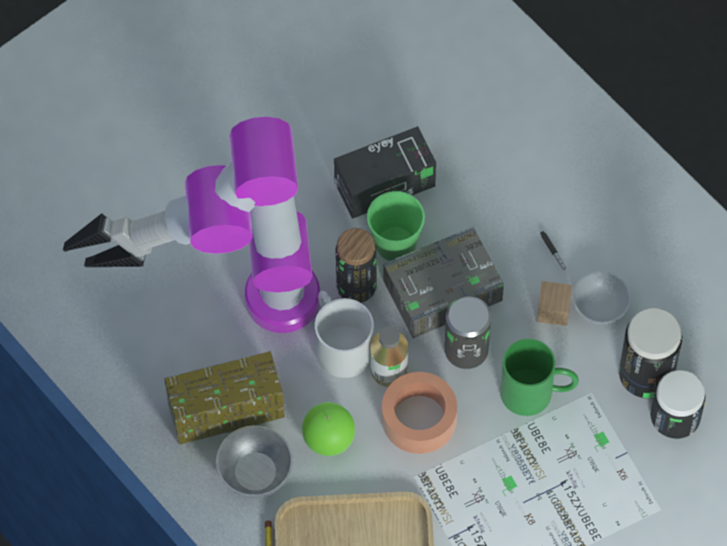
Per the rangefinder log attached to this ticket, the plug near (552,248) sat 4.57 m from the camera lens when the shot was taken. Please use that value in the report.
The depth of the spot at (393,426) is 4.4 m.
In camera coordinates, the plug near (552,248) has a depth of 4.57 m.
